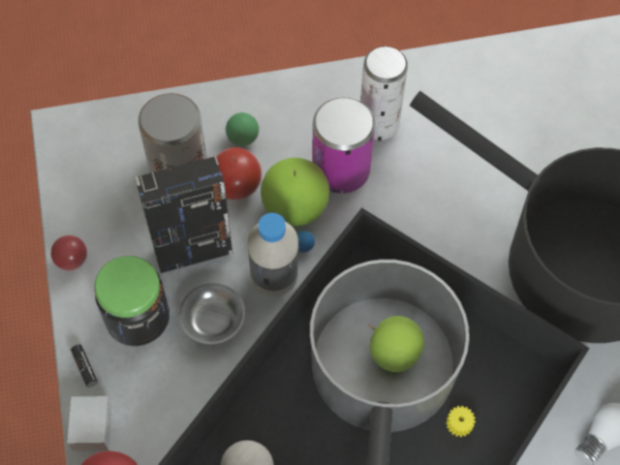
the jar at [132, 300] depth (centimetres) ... 116.4
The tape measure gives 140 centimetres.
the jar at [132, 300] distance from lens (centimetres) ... 140
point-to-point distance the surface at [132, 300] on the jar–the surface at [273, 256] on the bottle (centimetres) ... 19.5
